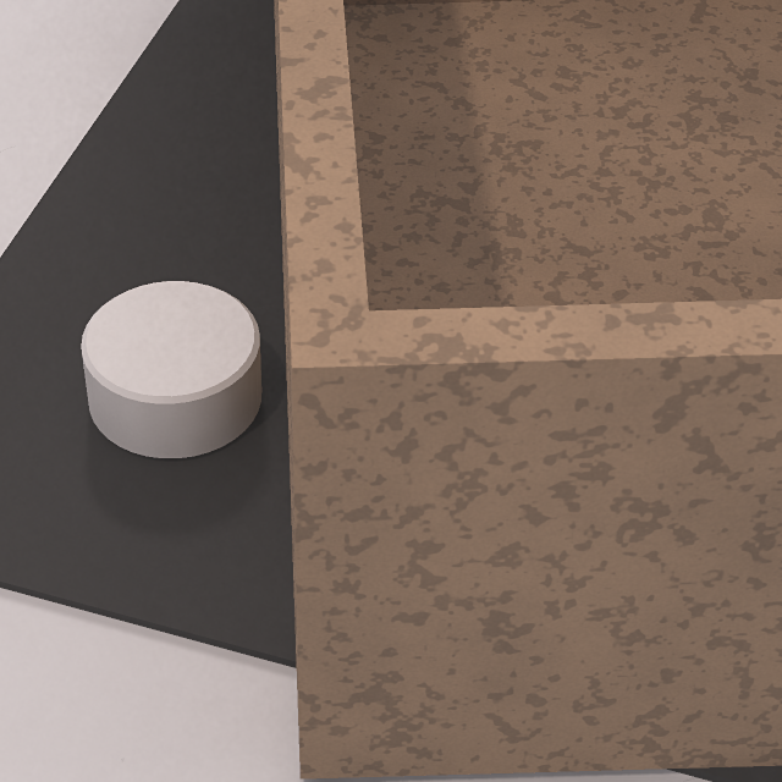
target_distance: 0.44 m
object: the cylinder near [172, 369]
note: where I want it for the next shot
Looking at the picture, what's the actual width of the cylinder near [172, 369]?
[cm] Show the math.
Depth ≈ 44.2 cm
Endpoints: (84, 373), (260, 365)
Apparent size = √((260 − 84)² + (373 − 365)²) = 176 px
Focal length ≈ 1820 px
Real size = depth × apparent size ÷ focal length = 44.2 × 176 ÷ 1820 = 4.3 cm
